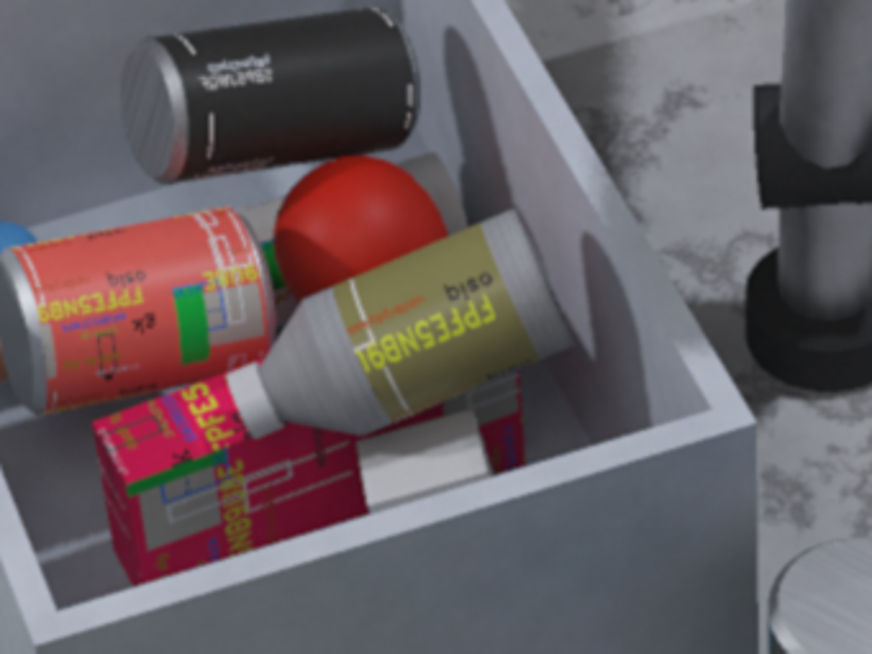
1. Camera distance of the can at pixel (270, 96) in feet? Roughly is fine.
6
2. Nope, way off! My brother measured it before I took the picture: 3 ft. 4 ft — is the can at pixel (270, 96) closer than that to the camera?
Yes.
